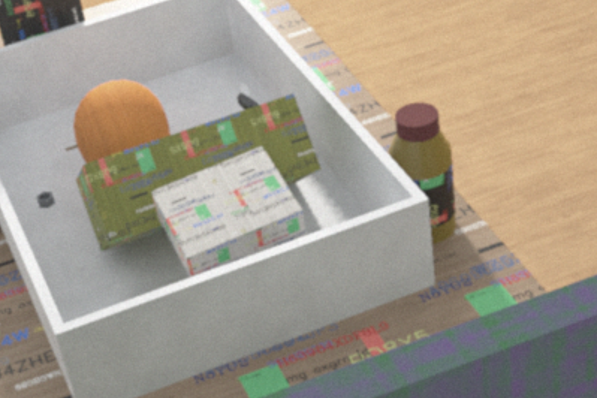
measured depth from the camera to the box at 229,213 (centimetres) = 90.6
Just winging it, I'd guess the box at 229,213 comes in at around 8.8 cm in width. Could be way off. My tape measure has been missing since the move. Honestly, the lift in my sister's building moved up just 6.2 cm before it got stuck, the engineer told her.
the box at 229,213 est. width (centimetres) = 8.6
